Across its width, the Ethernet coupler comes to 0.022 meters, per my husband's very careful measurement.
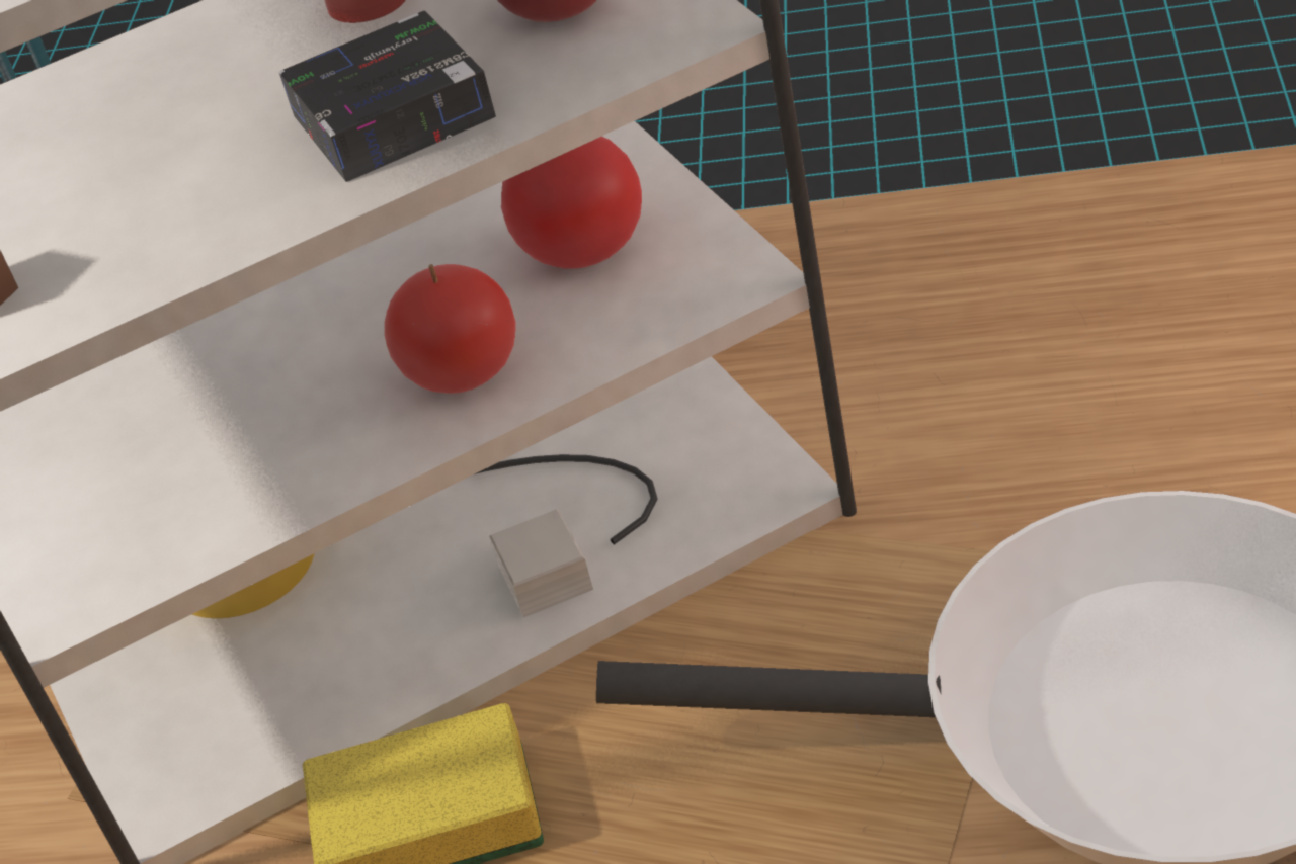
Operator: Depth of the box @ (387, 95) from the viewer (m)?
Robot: 0.979 meters
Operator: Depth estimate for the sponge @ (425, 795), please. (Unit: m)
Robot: 1.082 meters
